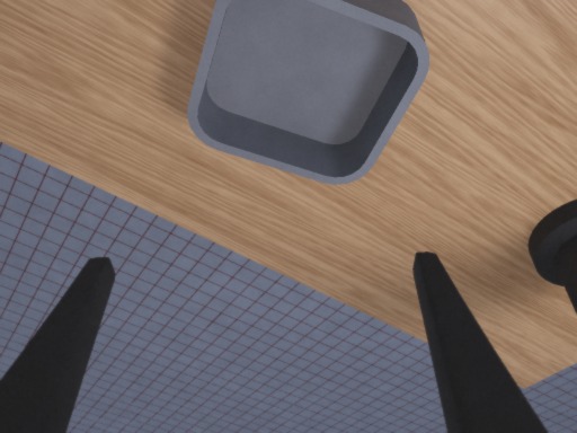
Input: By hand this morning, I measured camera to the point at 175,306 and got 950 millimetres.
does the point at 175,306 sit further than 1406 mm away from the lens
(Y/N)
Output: N
